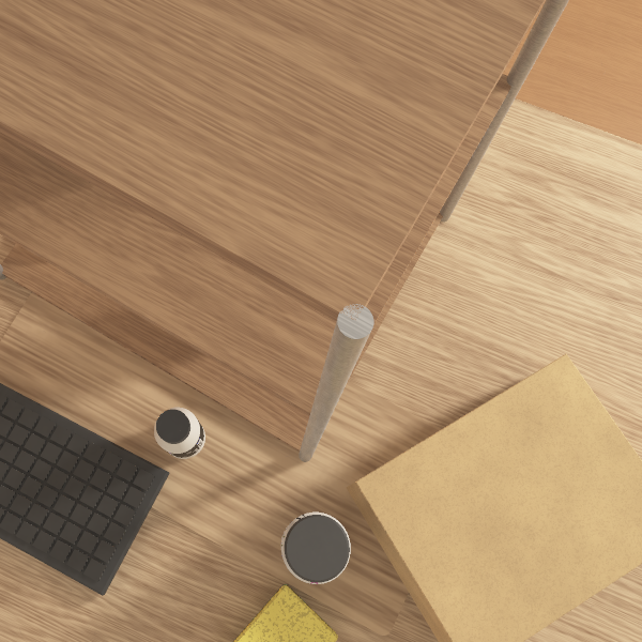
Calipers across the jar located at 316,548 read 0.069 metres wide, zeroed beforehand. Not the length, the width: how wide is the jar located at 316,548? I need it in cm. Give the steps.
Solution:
True span ≈ 6.9 cm (given)
So the width is 6.9 cm.
